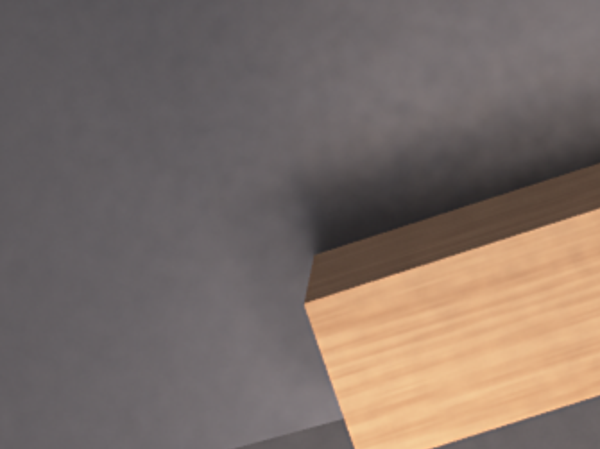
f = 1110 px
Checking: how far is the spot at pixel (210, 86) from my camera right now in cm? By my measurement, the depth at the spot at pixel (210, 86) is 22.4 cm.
22.4

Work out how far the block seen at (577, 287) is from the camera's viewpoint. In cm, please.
19.1

